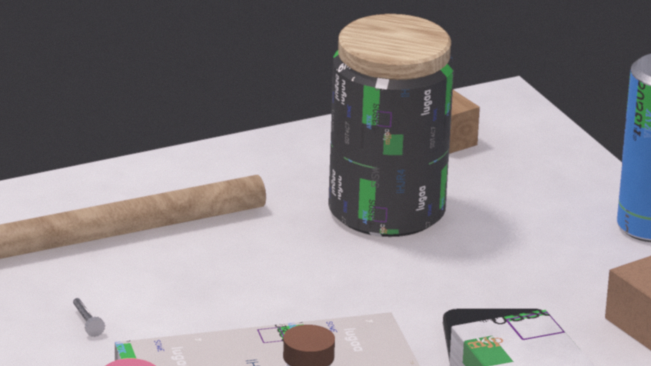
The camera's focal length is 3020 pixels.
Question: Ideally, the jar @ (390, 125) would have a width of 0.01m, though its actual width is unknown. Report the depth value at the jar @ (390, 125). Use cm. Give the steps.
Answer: True size: about 8.7 cm
Endpoints: (331, 123), (449, 127)
Apparent size = sqrt((449 - 331)^2 + (127 - 123)^2) = 118 px
Depth = focal length * true size / apparent size = 3020 * 8.7 / 118 = 222.7 cm
